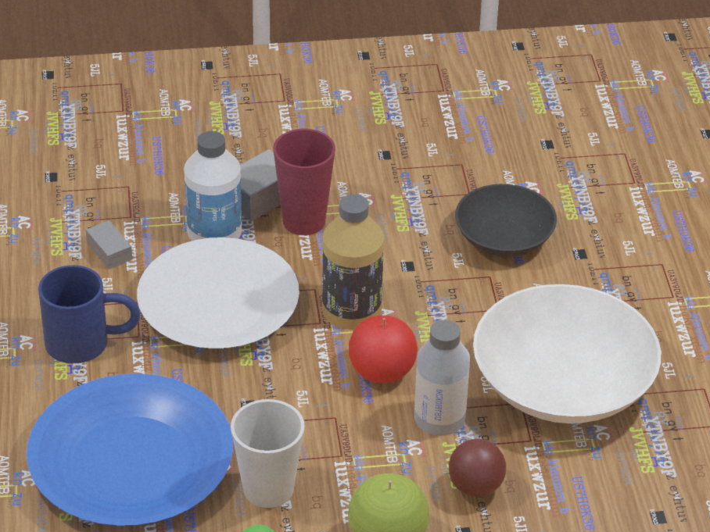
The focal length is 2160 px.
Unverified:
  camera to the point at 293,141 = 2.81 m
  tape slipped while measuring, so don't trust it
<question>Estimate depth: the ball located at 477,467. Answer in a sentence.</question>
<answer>It's about 2.09 m away.</answer>
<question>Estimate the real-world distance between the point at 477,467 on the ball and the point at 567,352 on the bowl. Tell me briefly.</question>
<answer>roughly 0.23 m</answer>
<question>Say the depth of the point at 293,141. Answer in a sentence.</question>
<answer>I'd say 2.38 m.</answer>
